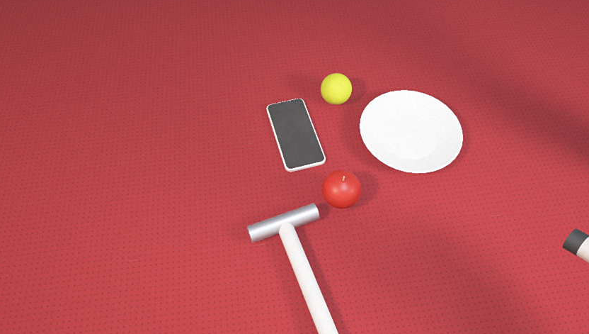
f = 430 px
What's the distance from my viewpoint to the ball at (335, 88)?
around 763 mm
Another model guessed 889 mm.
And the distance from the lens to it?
around 763 mm
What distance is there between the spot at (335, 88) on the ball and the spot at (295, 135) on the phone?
around 108 mm
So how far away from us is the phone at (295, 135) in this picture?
around 761 mm
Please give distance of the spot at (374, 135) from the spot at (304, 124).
around 126 mm
